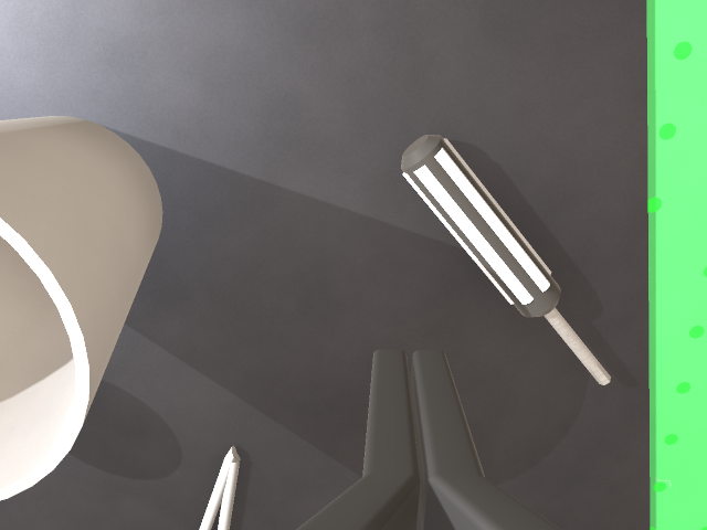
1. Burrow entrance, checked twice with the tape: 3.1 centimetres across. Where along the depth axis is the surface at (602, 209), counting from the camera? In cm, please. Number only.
22.6
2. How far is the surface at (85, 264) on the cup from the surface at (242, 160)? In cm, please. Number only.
8.9
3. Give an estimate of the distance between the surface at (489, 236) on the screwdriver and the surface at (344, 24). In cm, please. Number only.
8.5
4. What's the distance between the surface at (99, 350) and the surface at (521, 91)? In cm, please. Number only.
15.5
